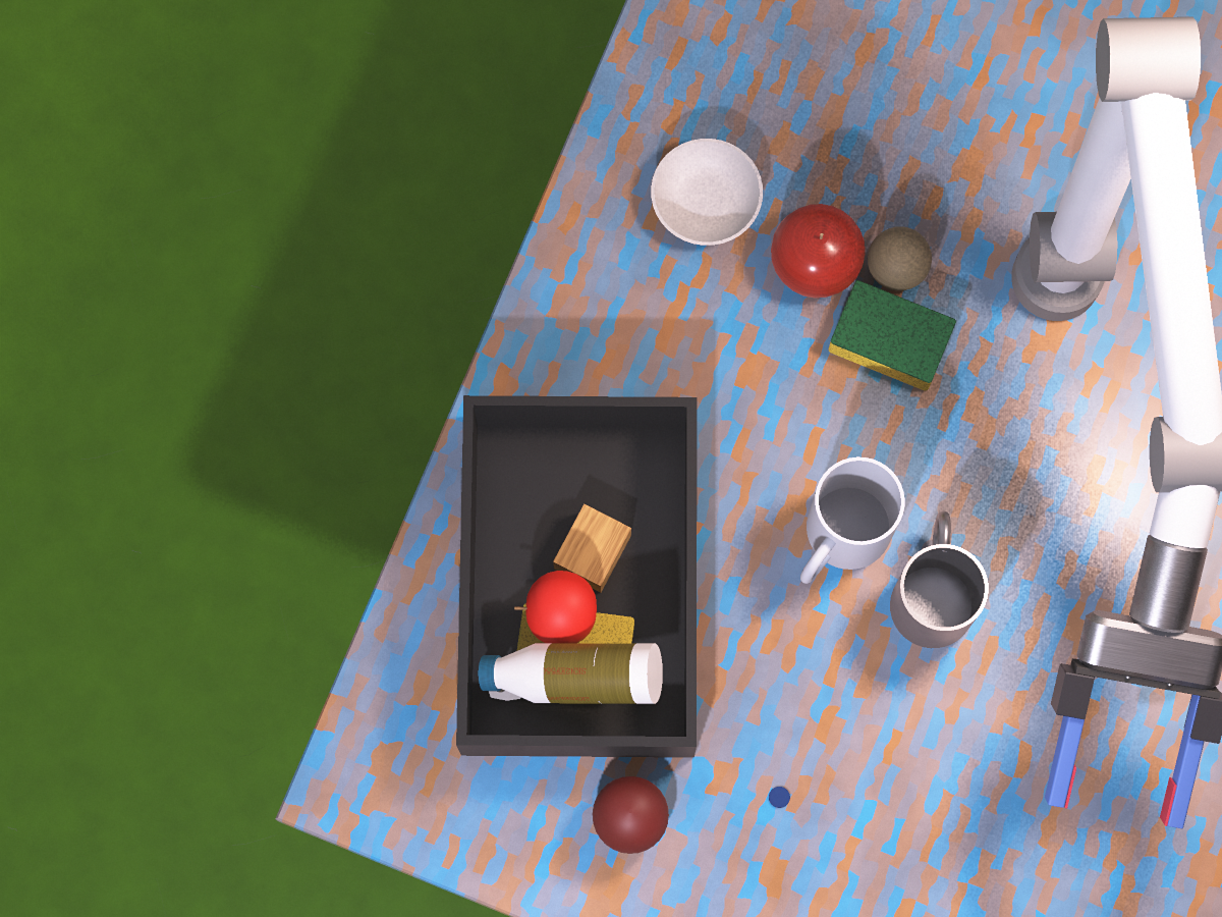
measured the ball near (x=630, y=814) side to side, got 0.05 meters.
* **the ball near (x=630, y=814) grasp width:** 0.05 meters
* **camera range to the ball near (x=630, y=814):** 1.83 meters
